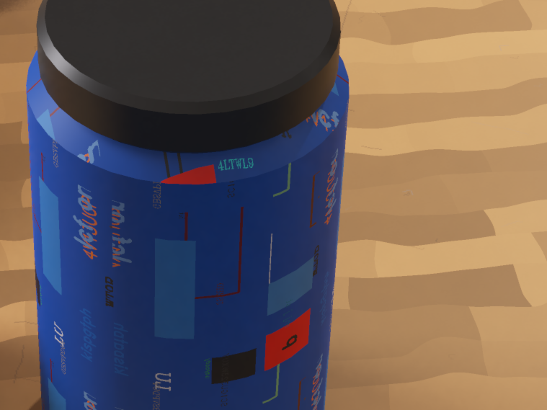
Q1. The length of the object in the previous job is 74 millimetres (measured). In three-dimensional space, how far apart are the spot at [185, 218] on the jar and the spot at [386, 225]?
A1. ~179 millimetres

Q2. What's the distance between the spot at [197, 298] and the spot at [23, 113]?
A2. ~207 millimetres

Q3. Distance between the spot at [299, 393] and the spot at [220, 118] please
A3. ~102 millimetres

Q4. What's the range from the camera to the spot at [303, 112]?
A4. ~492 millimetres

